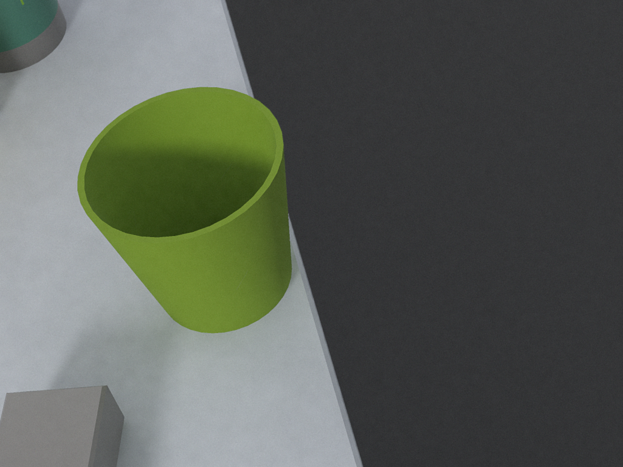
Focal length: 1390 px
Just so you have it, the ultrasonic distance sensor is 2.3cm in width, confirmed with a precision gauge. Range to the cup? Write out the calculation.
Actual size ≈ 8.3 cm
Edges: (129, 266), (282, 141)
Apparent size = sqrt((282 - 129)^2 + (266 - 141)^2) = 198 px
Distance from the camera = focal length * actual size / apparent size = 1390 * 8.3 / 198 = 58.3 cm
